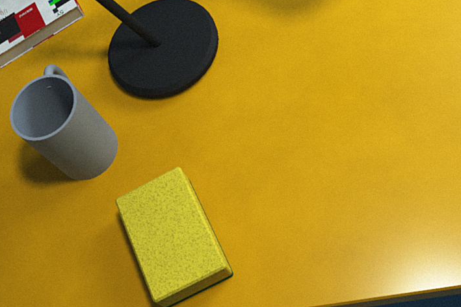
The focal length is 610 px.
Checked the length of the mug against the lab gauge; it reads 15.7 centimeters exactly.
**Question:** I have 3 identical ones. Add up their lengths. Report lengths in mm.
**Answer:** 471 millimeters

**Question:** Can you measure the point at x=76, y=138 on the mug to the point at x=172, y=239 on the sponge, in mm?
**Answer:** 173 millimeters

